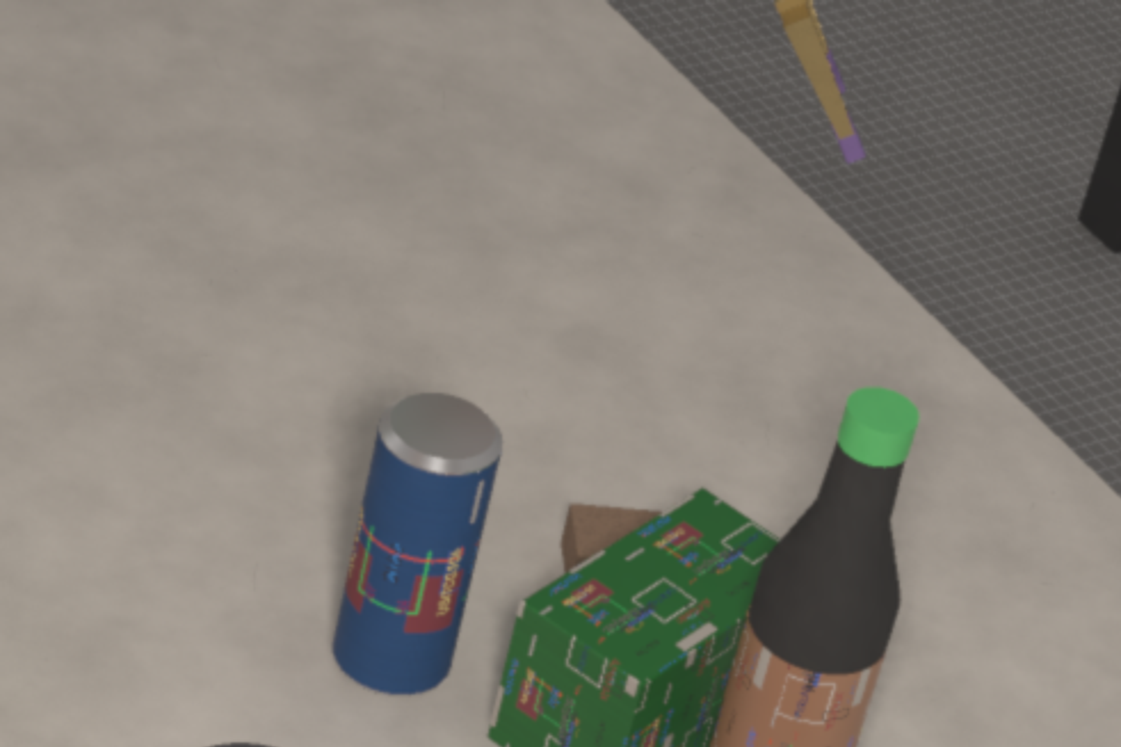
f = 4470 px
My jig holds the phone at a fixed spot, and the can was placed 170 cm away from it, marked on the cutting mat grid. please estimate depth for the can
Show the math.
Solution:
Distance = 170.0 cm (as stated)
No estimate is needed, so the answer is 170.0 cm.
